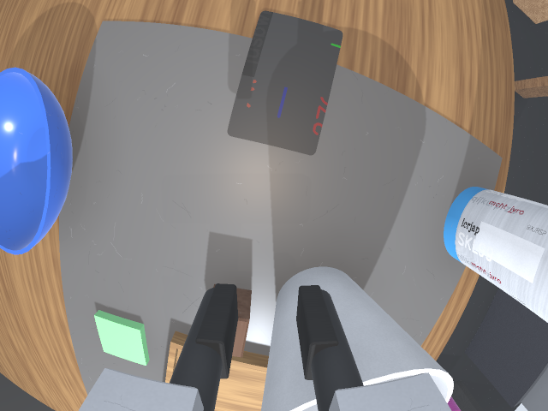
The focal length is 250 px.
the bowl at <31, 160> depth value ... 0.134 meters
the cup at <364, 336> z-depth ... 0.082 meters
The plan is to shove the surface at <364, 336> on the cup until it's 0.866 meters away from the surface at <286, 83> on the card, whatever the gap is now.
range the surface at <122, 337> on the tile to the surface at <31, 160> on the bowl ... 0.165 meters
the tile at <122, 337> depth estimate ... 0.165 meters
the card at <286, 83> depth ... 0.138 meters
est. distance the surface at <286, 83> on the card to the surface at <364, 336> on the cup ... 0.136 meters
